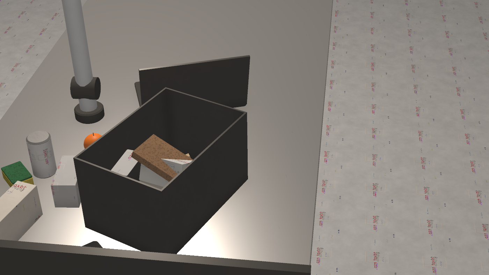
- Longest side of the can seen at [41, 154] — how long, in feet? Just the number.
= 0.4
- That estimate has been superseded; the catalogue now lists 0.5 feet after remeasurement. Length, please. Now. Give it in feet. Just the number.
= 0.5
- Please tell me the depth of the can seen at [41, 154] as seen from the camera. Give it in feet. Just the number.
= 7.7
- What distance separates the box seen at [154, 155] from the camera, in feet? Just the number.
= 7.1
